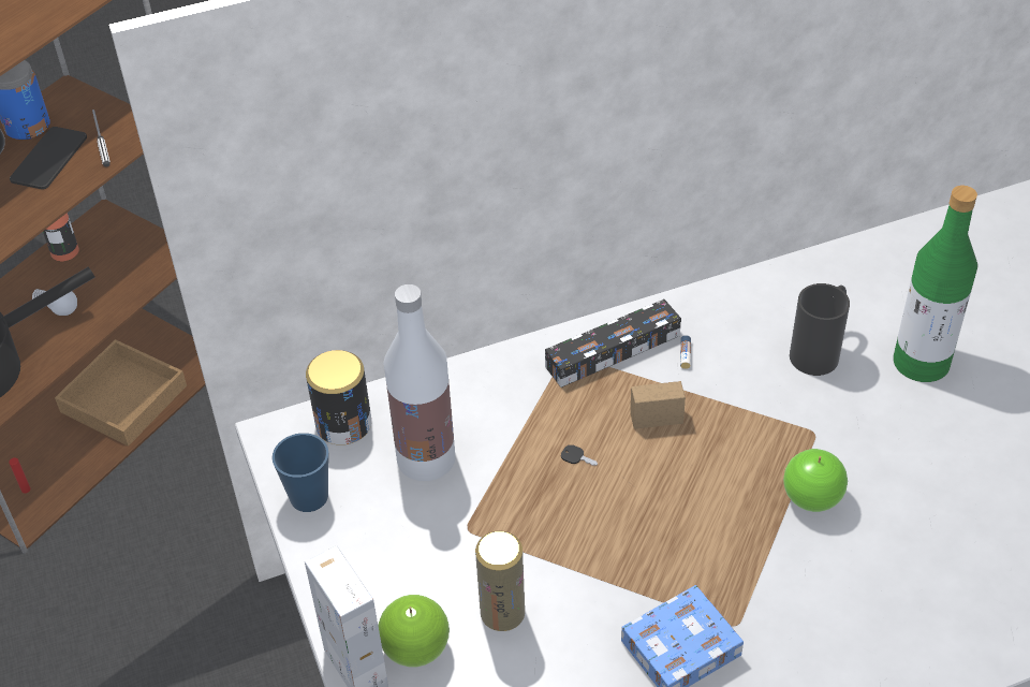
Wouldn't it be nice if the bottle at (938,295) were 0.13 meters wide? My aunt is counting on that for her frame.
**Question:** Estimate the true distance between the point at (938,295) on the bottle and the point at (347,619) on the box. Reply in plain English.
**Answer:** Just about 0.85 meters.

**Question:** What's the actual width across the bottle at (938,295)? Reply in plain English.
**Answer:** Looks like 0.07 meters.

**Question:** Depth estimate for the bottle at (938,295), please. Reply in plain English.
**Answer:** The bottle at (938,295) sits about 1.89 meters away.

